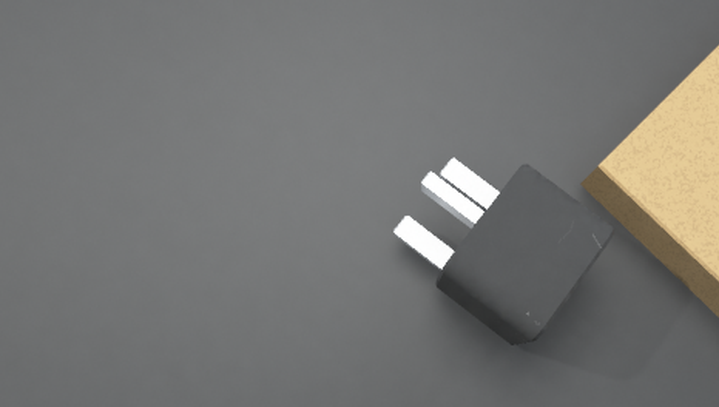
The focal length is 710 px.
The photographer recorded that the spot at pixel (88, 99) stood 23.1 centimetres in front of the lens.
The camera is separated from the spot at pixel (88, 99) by 23.1 centimetres.
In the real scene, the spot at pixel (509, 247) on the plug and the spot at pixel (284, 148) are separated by 8.4 centimetres, point to point.
